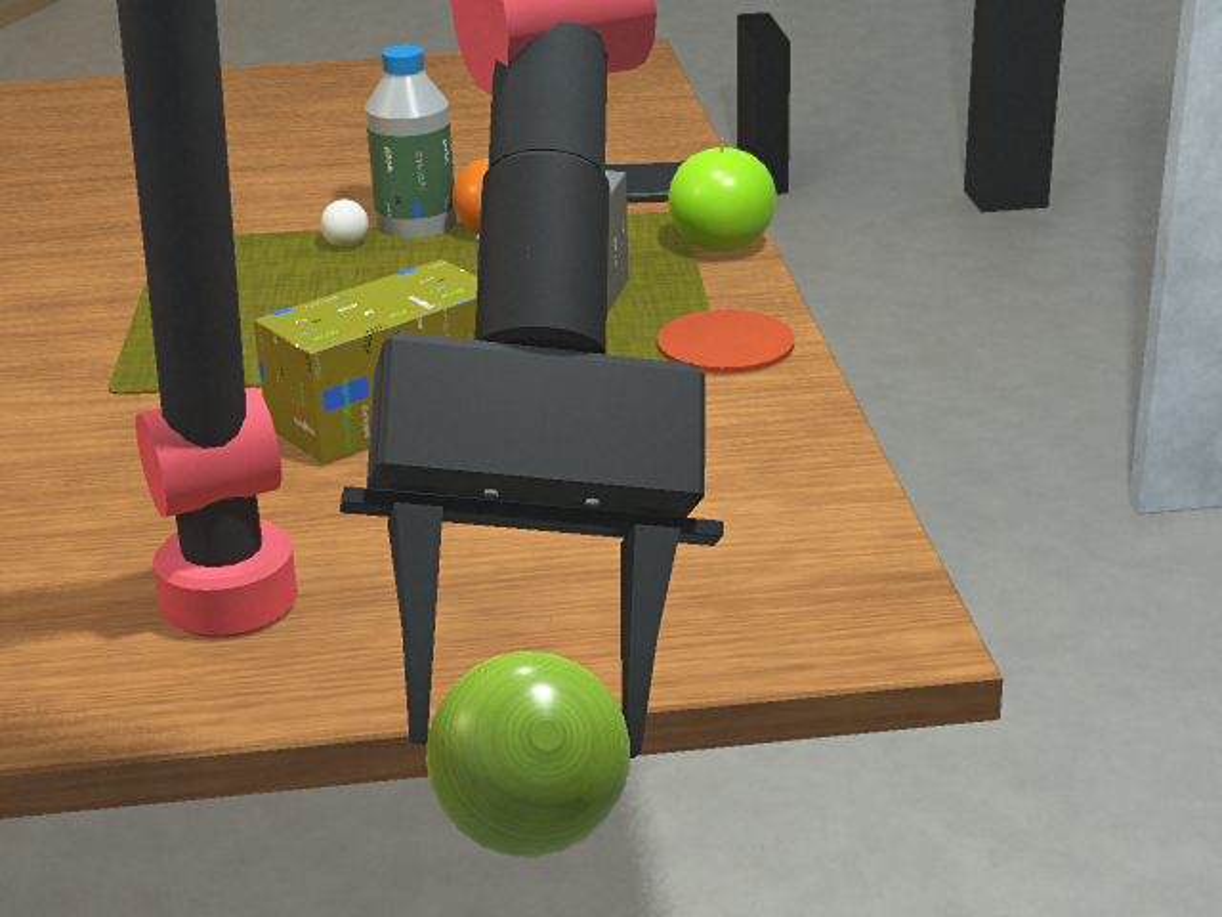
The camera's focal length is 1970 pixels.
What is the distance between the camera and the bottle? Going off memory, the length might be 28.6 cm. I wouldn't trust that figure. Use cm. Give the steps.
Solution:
True span ≈ 13.9 cm
Endpoints: (401, 46), (417, 236)
Span in the image = √((417 − 401)² + (236 − 46)²) = 191 px
Distance from the camera = focal length × true span ÷ span in the image = 1970 × 13.9 ÷ 191 = 143.4 cm
